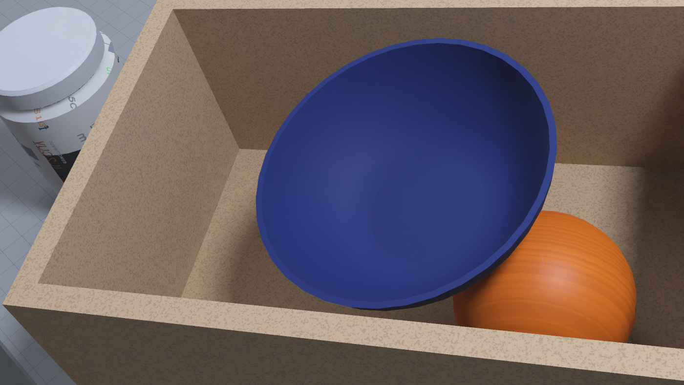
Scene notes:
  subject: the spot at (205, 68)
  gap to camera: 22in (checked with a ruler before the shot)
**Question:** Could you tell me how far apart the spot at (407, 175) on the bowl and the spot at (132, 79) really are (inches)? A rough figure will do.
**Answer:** Around 6in

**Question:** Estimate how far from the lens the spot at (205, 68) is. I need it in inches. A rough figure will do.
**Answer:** 22in

